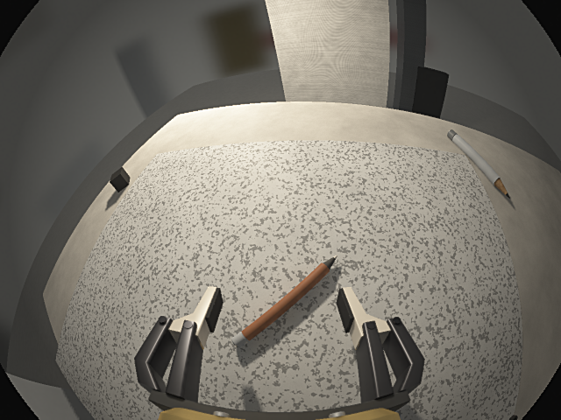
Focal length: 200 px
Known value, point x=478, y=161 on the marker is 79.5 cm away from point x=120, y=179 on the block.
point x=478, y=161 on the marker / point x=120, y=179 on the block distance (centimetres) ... 79.5
